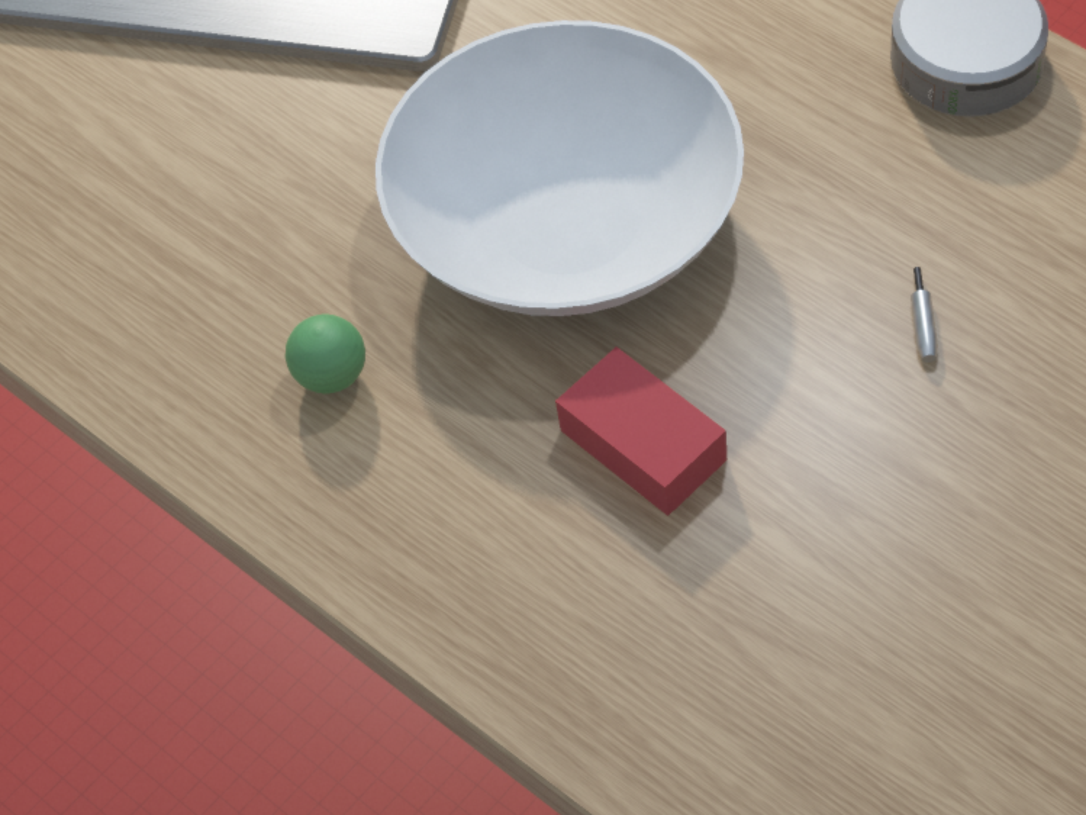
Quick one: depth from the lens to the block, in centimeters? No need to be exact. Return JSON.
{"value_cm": 103}

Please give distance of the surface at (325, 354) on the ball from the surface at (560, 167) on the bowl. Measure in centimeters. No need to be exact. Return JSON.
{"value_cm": 18}

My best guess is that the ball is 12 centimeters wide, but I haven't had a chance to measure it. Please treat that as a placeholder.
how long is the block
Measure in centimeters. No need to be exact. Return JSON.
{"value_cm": 8}

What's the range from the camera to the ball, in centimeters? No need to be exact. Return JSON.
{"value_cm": 105}

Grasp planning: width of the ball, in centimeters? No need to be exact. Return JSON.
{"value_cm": 4}

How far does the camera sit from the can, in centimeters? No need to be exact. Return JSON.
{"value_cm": 115}

